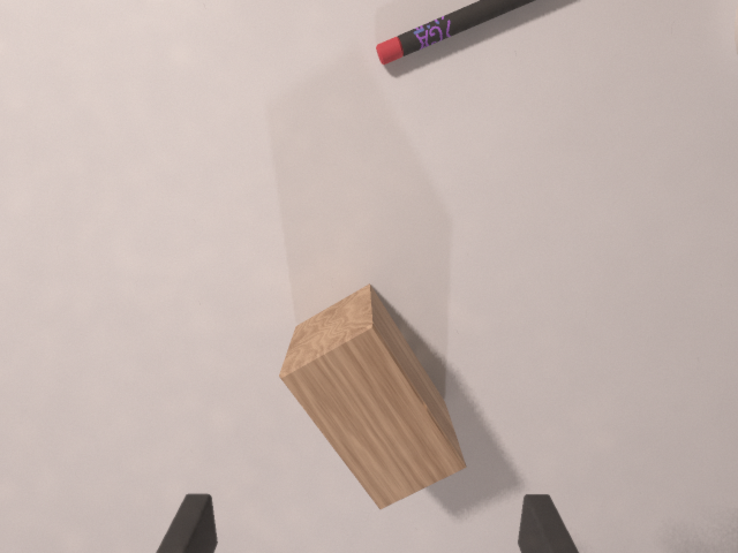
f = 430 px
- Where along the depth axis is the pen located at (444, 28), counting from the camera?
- About 224 mm.
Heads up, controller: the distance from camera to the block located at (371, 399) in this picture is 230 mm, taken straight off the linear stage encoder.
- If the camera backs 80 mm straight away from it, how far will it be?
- 310 mm.
